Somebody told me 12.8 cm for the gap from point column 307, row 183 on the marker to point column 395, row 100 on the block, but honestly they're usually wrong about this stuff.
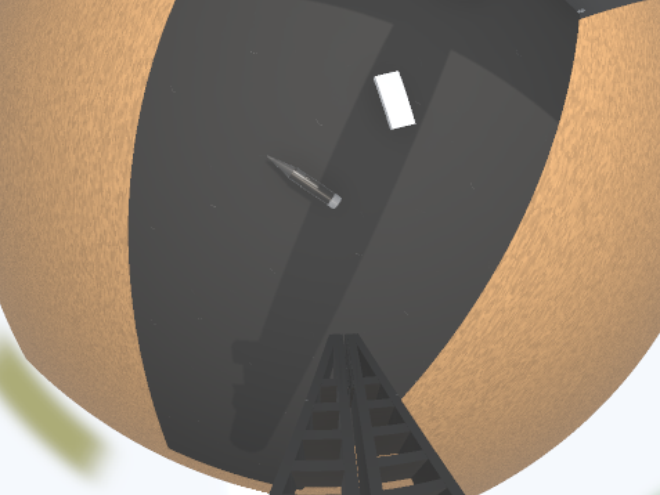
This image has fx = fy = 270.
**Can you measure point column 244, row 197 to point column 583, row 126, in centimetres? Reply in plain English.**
The Euclidean distance from point column 244, row 197 to point column 583, row 126 measures 156.1 cm.

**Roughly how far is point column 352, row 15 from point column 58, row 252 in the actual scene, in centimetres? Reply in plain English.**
The segment joining point column 352, row 15 and point column 58, row 252 has a length of 230.2 cm.

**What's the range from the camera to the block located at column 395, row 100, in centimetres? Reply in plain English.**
The camera is separated from the block located at column 395, row 100 by 30.1 cm.

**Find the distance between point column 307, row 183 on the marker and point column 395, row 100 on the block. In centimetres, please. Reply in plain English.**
Between point column 307, row 183 on the marker and point column 395, row 100 on the block, the distance is 15.9 cm.

